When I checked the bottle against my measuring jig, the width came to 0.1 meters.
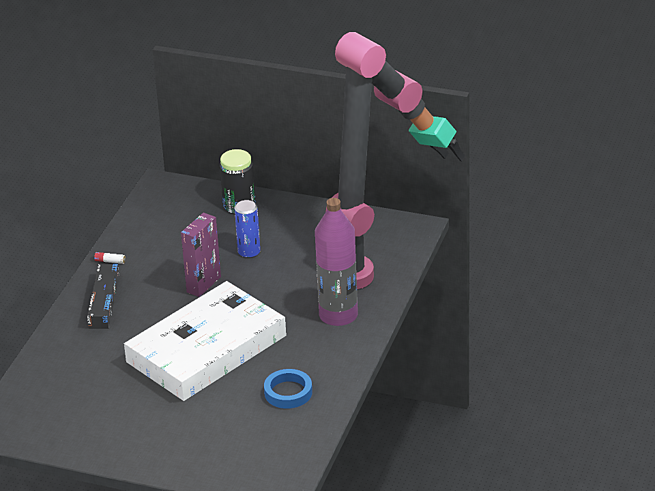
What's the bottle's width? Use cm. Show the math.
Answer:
Physical span ≈ 10.0 cm (your figure)
No estimate is needed, so the answer is 10.0 cm.
